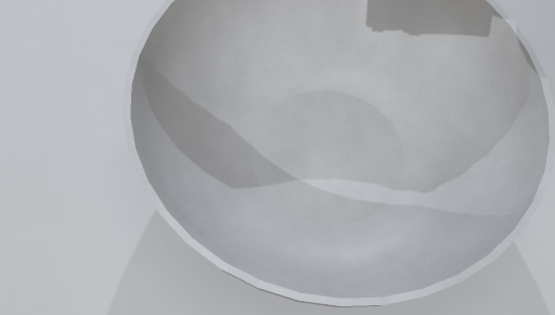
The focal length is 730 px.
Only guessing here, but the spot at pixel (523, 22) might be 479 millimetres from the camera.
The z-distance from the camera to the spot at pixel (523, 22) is 401 millimetres.
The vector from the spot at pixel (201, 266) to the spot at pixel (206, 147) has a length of 56 millimetres.
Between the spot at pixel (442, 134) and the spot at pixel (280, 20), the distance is 98 millimetres.
